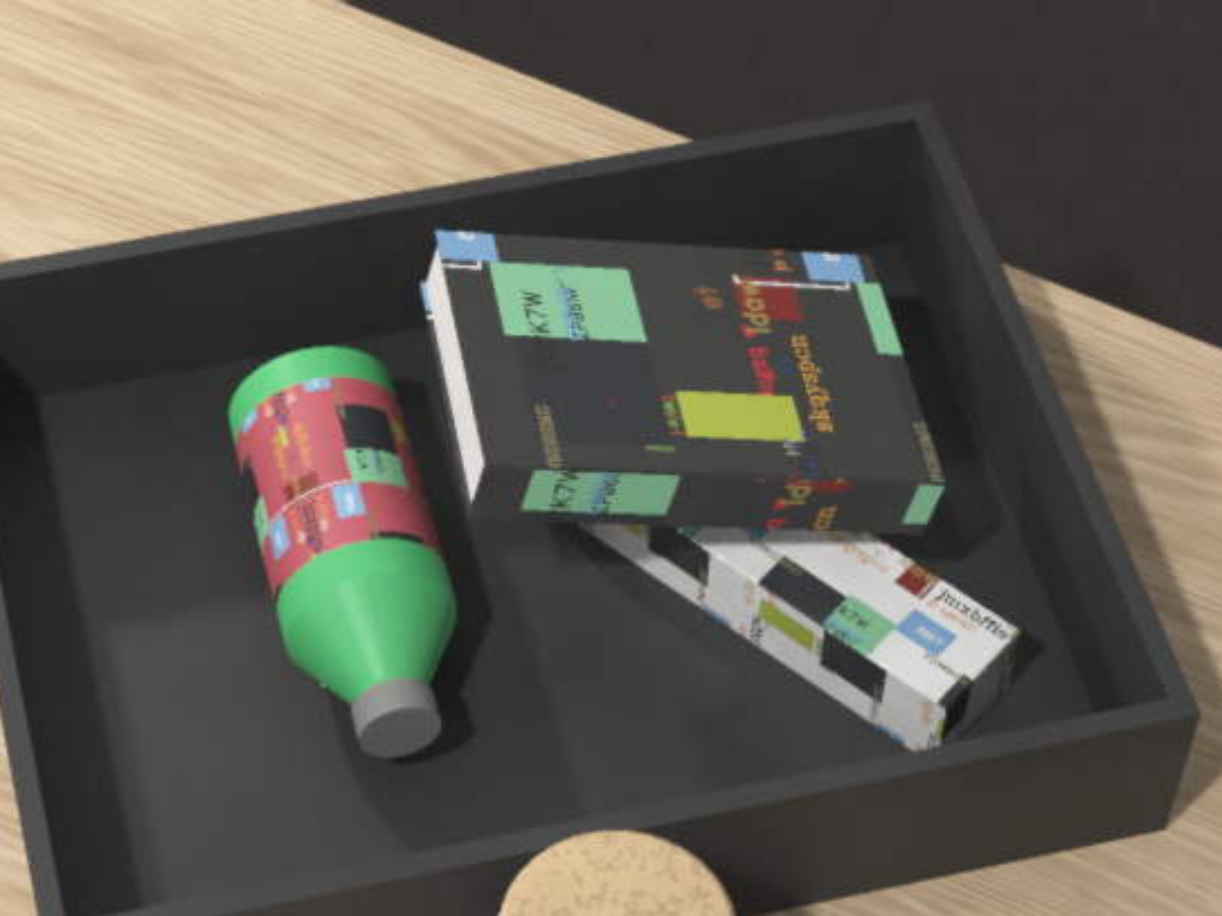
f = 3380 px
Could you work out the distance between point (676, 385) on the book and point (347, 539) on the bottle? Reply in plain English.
Roughly 0.4 feet in a straight line.

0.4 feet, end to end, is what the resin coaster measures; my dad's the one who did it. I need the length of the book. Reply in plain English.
That's around 0.6 feet.

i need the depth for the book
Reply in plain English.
About 4 feet from the camera.

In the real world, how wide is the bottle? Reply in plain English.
My estimate is 0.2 feet.

